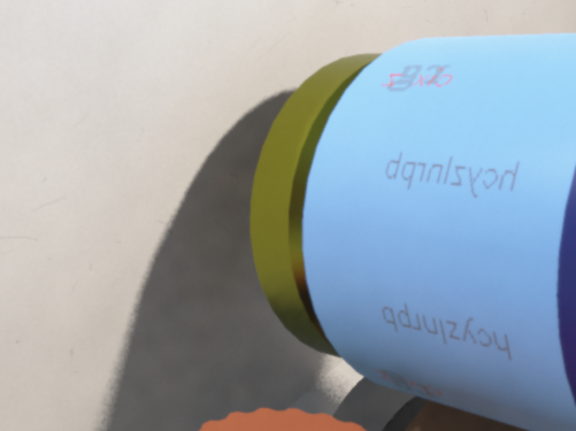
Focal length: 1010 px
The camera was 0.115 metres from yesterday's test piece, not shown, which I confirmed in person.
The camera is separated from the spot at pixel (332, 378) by 0.31 metres.
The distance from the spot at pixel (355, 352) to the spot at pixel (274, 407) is 0.118 metres.
